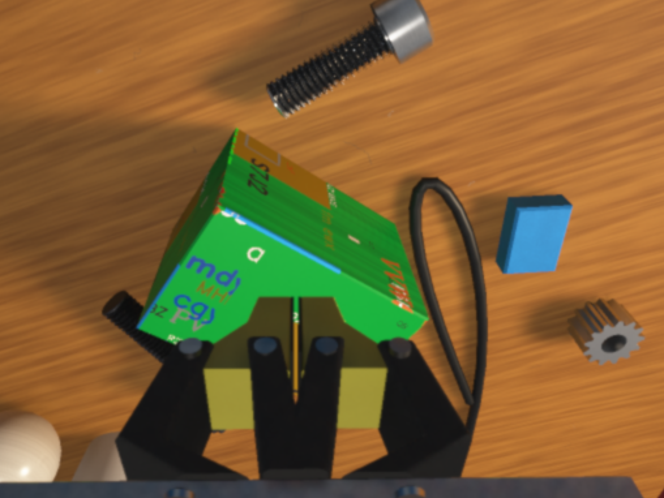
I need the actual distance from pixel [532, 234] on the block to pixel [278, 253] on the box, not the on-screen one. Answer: 13.7 cm
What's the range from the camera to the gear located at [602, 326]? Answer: 27.5 cm
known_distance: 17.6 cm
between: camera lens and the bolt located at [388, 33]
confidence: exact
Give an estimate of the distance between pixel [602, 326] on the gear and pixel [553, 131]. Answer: 11.5 cm
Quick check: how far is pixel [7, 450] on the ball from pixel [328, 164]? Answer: 23.2 cm
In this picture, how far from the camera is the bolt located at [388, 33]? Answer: 17.6 cm
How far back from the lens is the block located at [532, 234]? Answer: 24.3 cm
